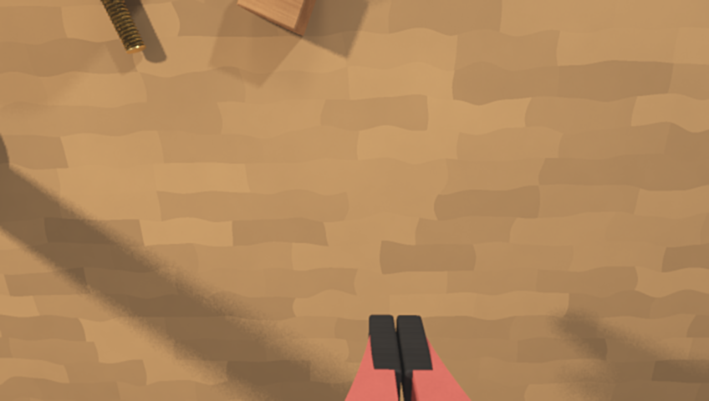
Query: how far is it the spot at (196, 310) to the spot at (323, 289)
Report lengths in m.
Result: 0.096 m.
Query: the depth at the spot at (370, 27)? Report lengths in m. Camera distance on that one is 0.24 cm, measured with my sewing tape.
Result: 0.24 cm can't be right. It looks like about 0.243 m.
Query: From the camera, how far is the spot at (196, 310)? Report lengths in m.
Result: 0.303 m.
